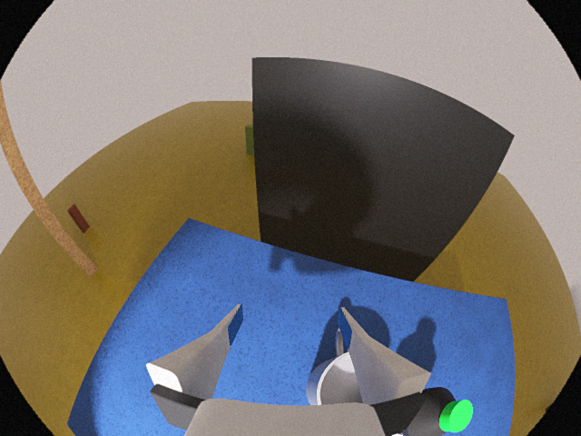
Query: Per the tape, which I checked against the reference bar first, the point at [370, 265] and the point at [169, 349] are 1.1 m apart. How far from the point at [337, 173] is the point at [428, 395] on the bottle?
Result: I get 0.769 m.
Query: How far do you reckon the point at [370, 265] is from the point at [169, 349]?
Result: 1.1 m, going by the figure you gave.
